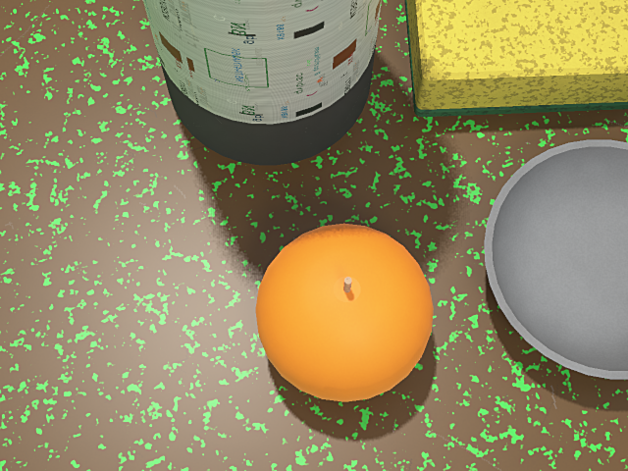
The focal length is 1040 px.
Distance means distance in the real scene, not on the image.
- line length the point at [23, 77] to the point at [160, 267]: 106 mm
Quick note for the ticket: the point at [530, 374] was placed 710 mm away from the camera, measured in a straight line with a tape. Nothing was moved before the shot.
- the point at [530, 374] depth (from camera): 710 mm
